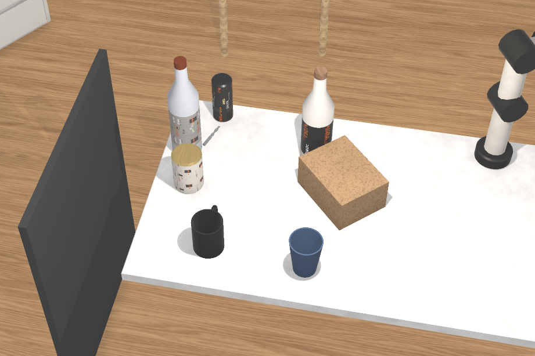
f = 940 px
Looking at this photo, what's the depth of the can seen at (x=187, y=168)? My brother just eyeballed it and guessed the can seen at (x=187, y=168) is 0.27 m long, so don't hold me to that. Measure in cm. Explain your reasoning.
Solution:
Physical span ≈ 12.4 cm
Opposite edges: (185, 143), (189, 193)
Apparent span = sqrt((189 - 185)^2 + (193 - 143)^2) = 50 px
Distance = focal length * physical span / apparent span = 940 * 12.4 / 50 = 233.1 cm
